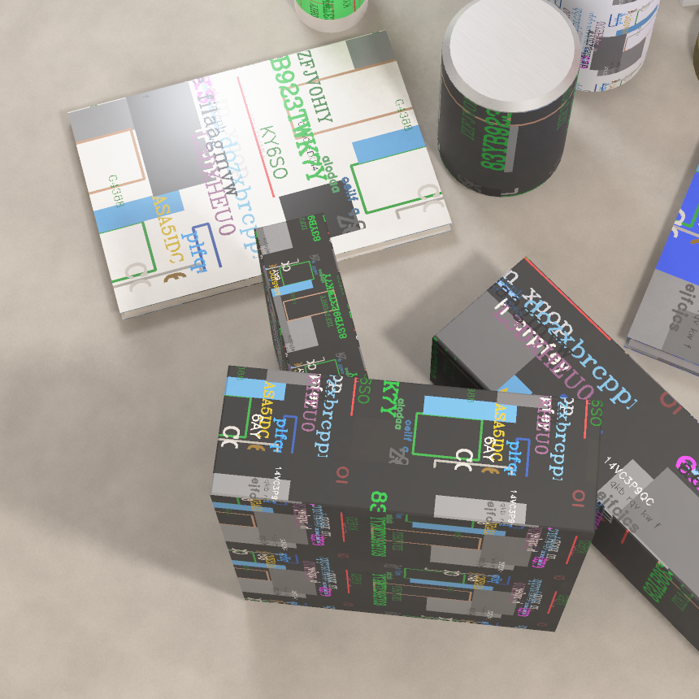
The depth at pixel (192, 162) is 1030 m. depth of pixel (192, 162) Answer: That 1030 m doesn't fit this picture. I'd estimate 1030 mm.
